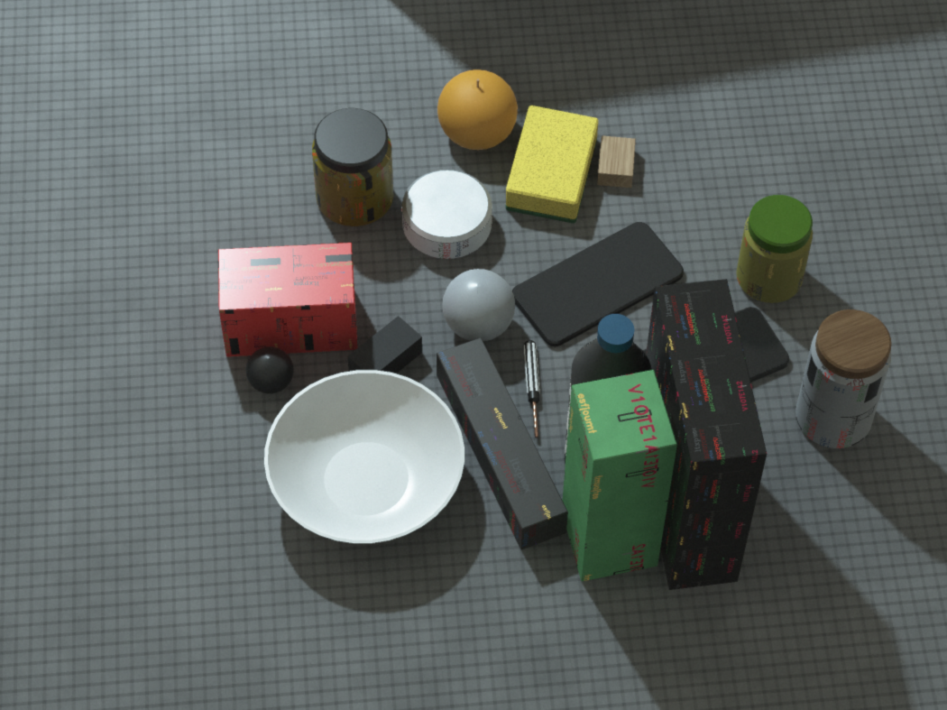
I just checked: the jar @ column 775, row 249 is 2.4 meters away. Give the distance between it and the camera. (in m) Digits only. 2.4
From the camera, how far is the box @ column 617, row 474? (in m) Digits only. 2.12
